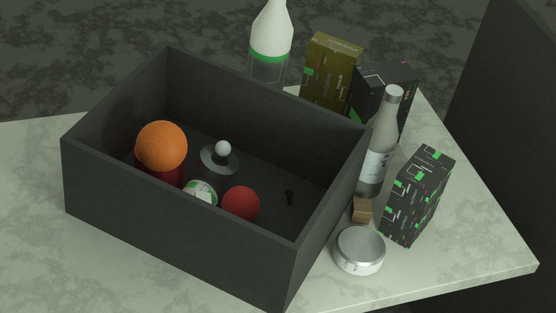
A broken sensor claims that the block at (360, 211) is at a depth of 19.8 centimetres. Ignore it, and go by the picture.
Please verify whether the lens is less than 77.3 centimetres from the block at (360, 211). no
